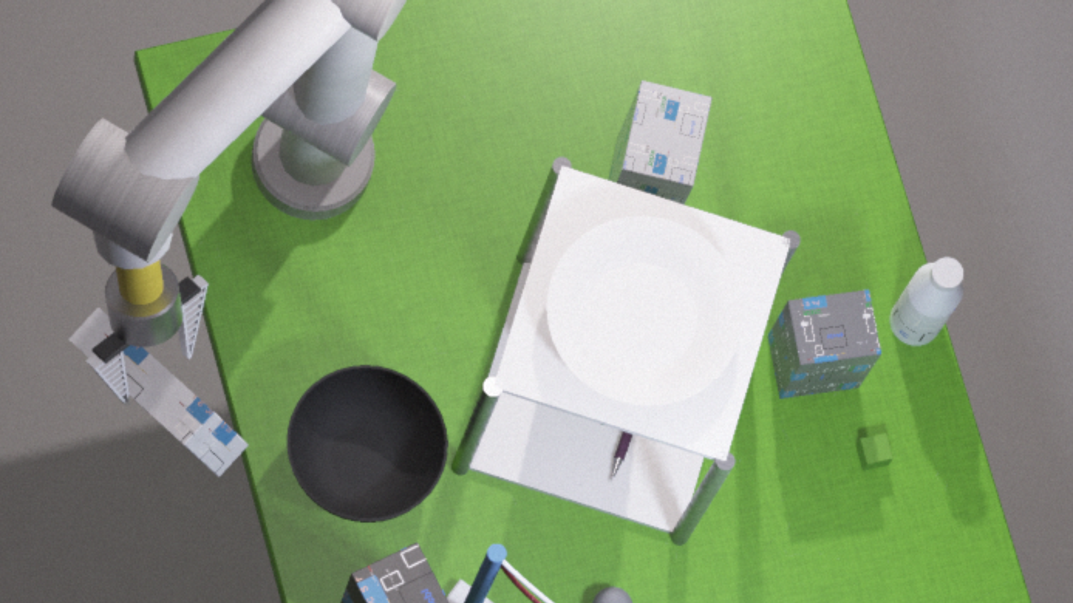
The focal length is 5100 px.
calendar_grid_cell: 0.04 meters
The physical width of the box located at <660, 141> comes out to 0.08 meters.
